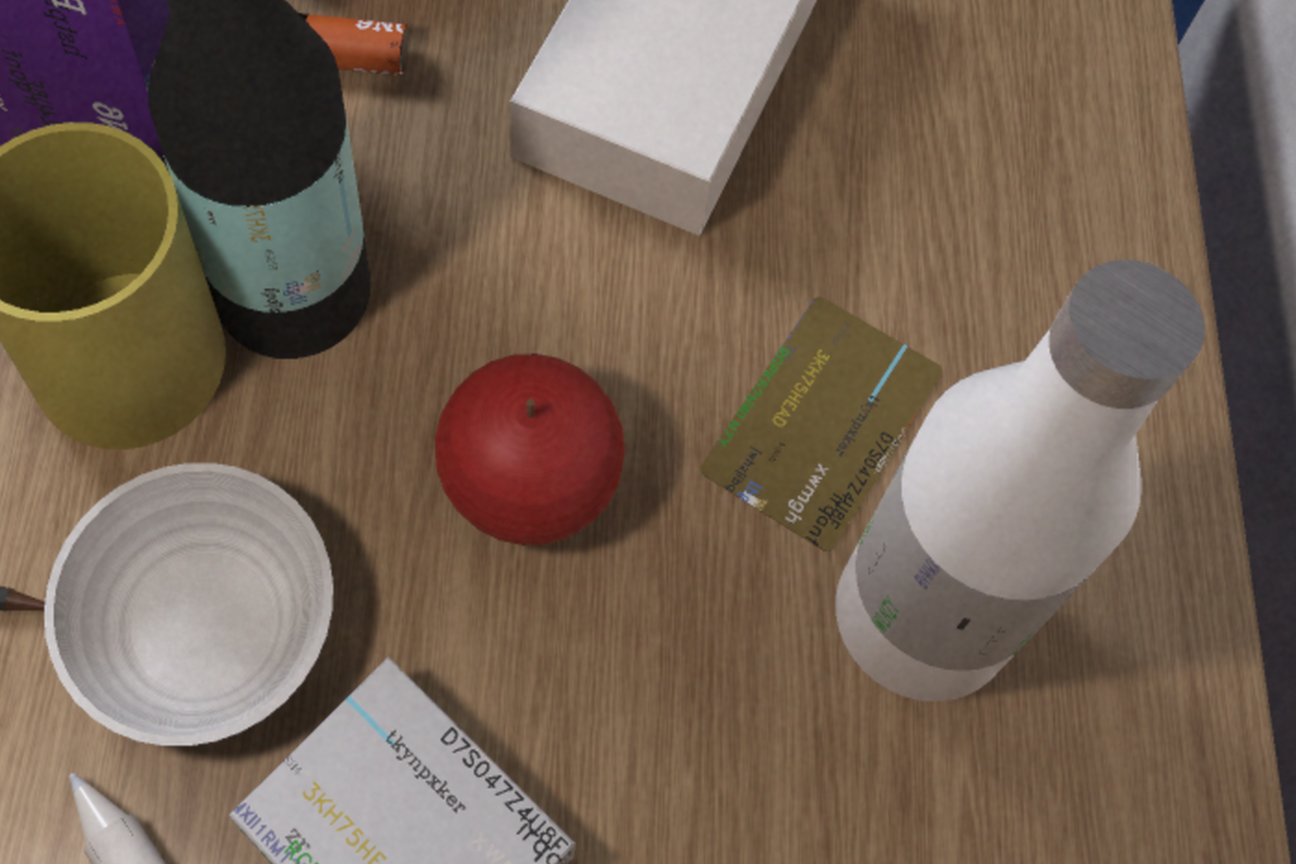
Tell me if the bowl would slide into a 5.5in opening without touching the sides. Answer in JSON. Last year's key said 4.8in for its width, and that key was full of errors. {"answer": true}
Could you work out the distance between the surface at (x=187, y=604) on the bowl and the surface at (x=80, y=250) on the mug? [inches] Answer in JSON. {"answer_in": 5.3}
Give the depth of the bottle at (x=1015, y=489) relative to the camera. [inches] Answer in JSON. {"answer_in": 17.4}
